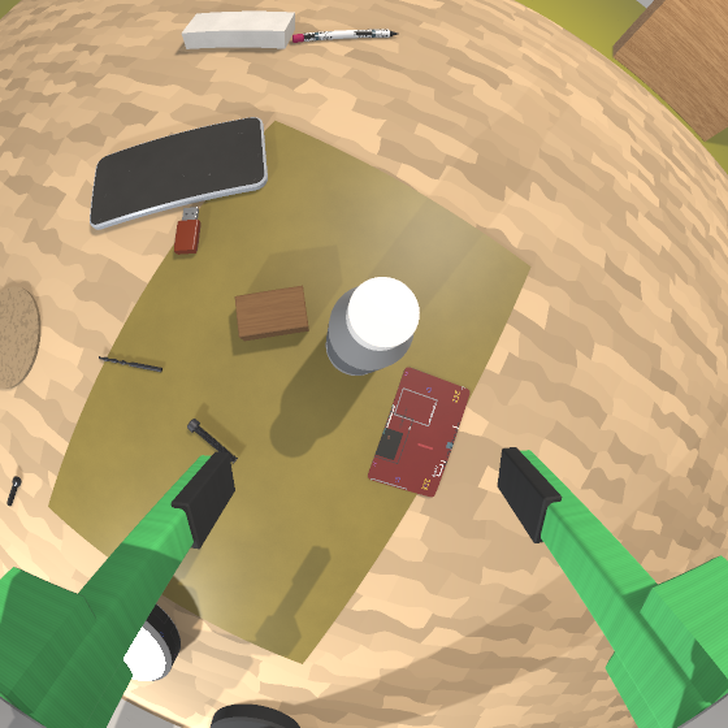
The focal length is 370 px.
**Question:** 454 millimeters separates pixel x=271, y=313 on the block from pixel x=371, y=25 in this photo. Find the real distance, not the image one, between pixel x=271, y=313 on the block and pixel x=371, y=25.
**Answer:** 454 millimeters.

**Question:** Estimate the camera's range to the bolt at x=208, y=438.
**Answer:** About 295 millimeters.

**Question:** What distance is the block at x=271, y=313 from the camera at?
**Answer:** About 293 millimeters.

